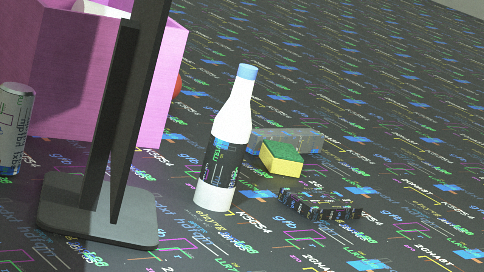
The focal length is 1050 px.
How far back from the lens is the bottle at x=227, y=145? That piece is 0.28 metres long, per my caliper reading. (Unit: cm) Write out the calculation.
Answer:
Real size ≈ 28.0 cm (as stated)
Edges: (209, 209), (249, 64)
Size in pixels = √((249 - 209)² + (209 - 64)²) = 150 px
Distance from the camera = focal length · real size / size in pixels = 1050 · 28.0 / 150 = 196.0 cm
